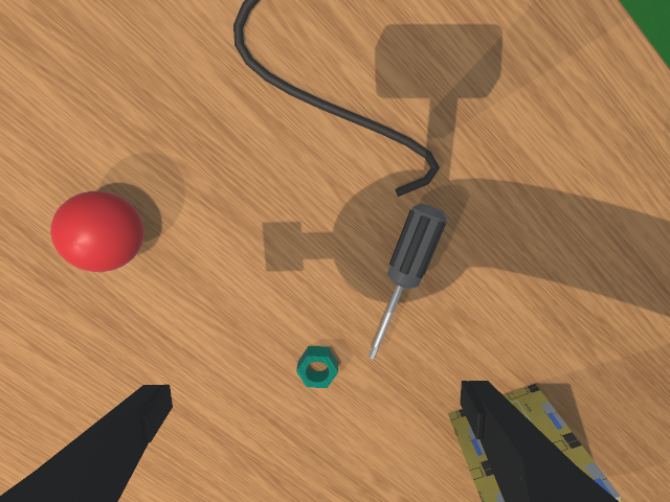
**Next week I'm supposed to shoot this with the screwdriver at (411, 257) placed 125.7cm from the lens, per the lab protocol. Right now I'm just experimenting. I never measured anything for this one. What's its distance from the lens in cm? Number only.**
25.3

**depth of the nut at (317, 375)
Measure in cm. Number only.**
30

